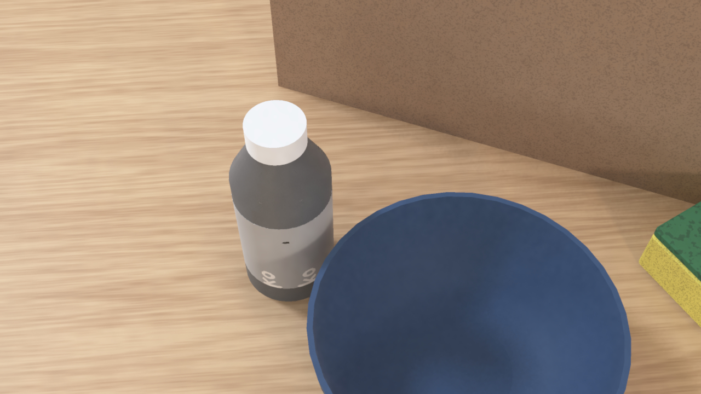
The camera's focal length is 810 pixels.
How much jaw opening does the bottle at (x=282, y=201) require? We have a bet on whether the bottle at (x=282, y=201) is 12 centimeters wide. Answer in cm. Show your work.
Depth ≈ 40.7 cm
Endpoints: (233, 202), (332, 198)
Span in the image = √((332 − 233)² + (202 − 198)²) = 99 px
Physical span = depth × span in the image / focal length = 40.7 × 99 / 810 = 5.0 cm
